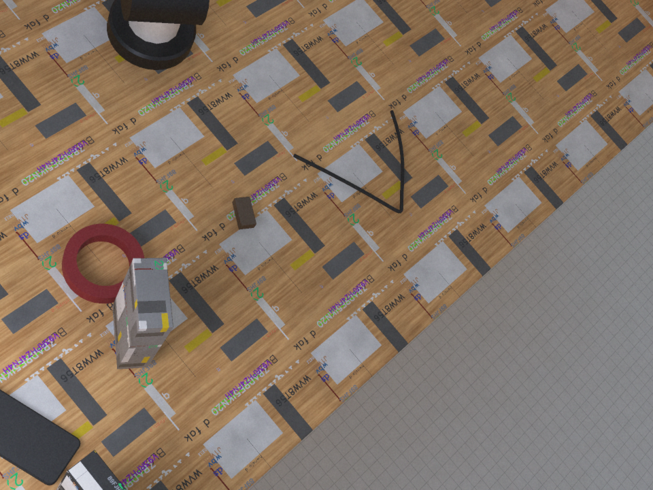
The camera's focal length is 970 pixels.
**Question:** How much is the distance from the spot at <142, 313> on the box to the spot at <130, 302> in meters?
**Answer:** approx. 0.056 m

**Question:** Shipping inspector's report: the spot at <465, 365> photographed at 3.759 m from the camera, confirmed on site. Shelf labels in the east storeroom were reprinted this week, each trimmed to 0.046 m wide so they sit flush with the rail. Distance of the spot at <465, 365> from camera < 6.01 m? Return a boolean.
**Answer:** true

